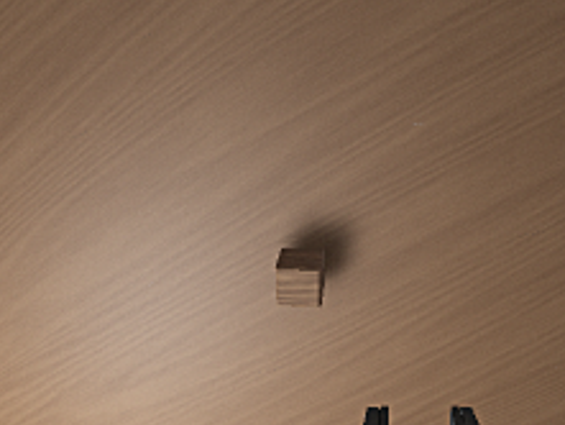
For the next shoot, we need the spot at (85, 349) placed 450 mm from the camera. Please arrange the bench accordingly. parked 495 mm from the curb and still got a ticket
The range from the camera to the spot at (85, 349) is 513 mm.
